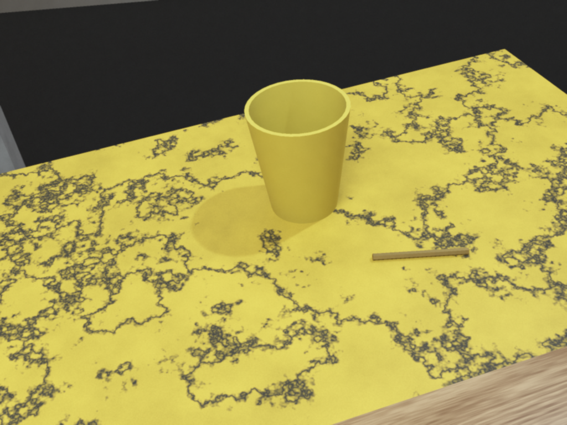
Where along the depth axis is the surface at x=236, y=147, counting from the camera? 0.587 m
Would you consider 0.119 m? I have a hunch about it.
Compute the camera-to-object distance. 0.587 m
